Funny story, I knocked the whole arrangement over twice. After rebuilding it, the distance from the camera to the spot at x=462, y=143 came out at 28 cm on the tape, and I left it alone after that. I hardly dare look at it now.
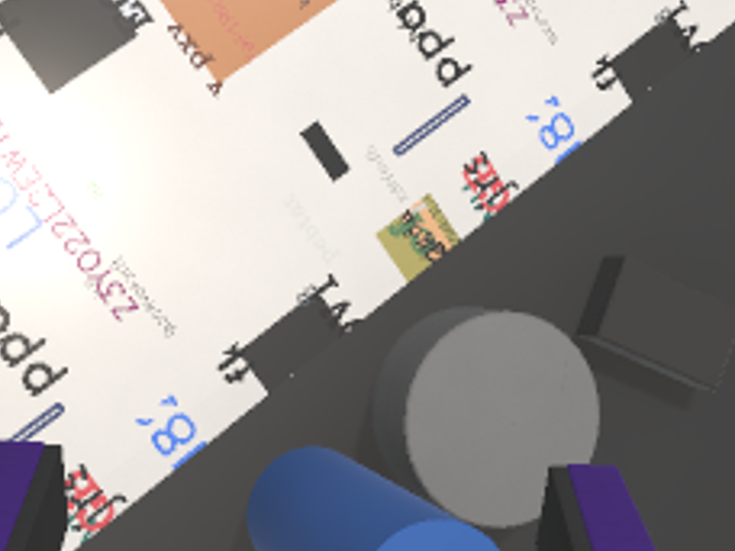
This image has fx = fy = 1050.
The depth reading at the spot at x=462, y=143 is 28 cm.
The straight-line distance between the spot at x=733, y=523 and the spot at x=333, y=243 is 15 cm.
